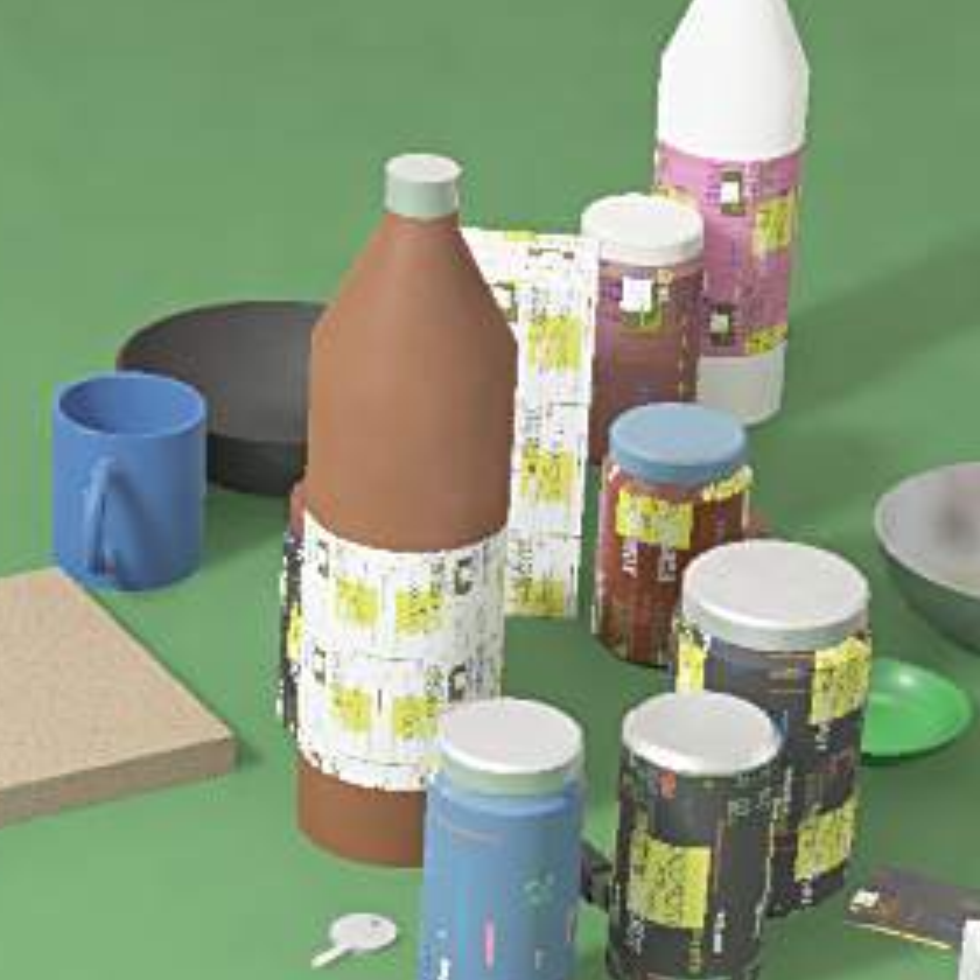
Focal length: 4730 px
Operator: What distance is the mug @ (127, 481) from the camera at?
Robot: 225 centimeters.
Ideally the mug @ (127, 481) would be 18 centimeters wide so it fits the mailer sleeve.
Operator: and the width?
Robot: 7 centimeters.
